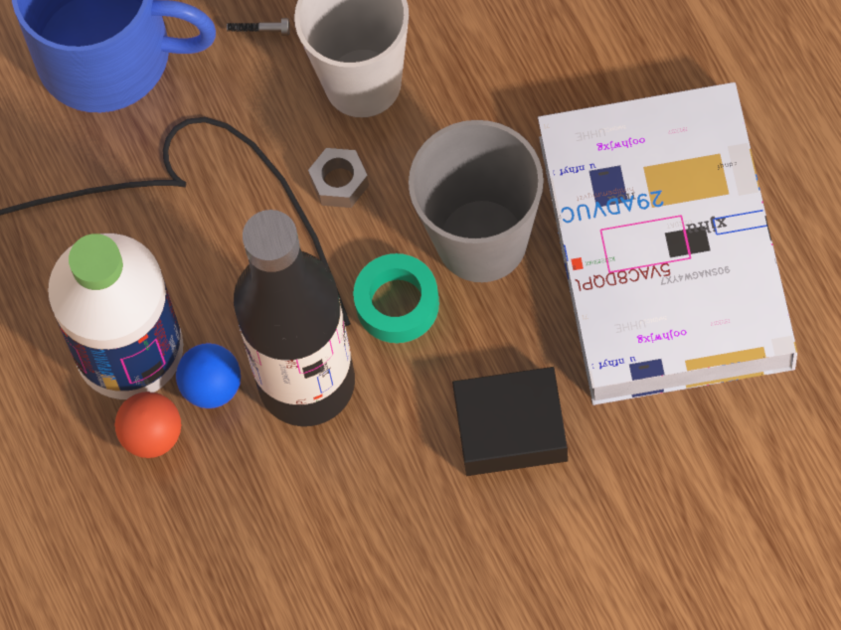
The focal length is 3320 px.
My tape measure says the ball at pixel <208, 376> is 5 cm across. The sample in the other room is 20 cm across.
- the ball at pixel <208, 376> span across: 5 cm
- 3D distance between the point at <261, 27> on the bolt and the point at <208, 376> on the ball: 33 cm
